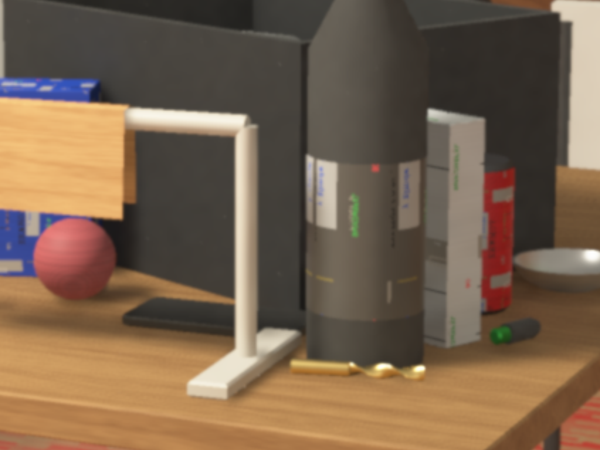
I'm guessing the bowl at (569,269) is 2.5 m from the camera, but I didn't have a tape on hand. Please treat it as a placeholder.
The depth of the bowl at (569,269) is 2.08 m.
